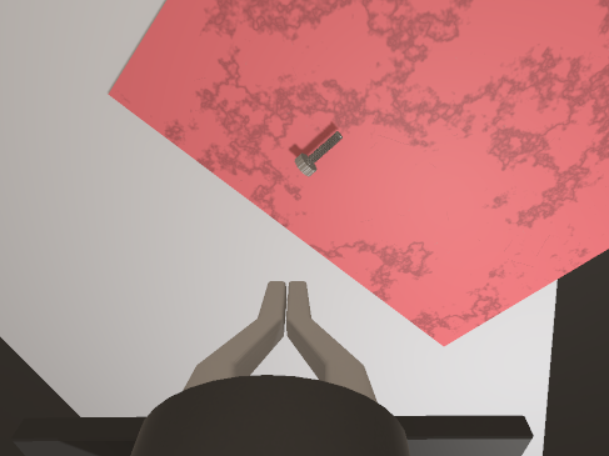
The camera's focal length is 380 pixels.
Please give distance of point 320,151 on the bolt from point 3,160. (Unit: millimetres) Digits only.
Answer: 352
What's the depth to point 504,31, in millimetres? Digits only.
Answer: 332
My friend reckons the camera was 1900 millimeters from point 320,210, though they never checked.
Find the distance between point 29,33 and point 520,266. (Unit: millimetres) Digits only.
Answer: 588
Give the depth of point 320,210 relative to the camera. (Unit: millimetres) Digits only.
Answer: 445
